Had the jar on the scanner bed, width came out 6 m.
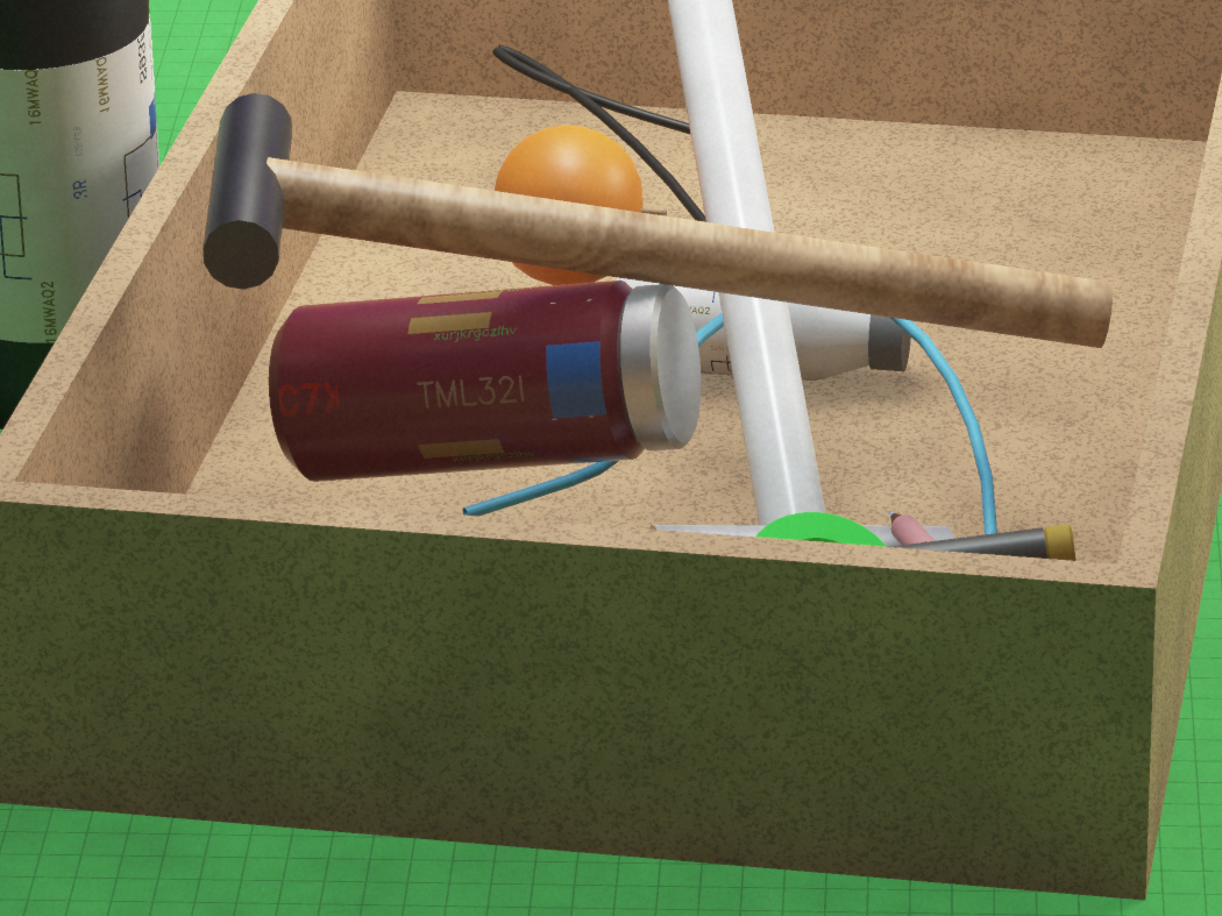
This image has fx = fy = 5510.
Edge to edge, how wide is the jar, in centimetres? That 6 m doesn't fit this picture. I'd estimate 6 cm.
